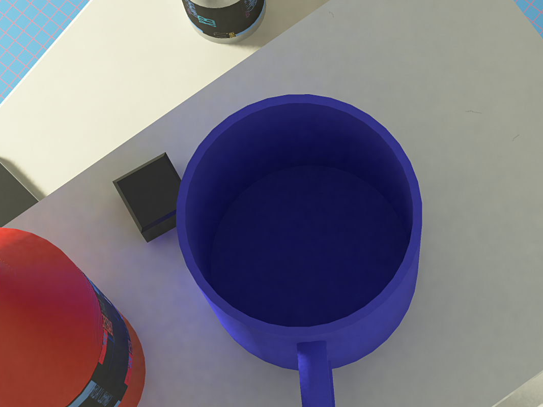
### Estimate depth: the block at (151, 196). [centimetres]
About 75.2 cm

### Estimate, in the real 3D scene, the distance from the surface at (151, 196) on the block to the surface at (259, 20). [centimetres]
About 65.8 cm

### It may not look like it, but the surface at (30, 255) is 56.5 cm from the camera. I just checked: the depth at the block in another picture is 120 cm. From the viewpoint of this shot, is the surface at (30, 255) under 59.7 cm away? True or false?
True

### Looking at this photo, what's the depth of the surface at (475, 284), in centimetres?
About 70.5 cm

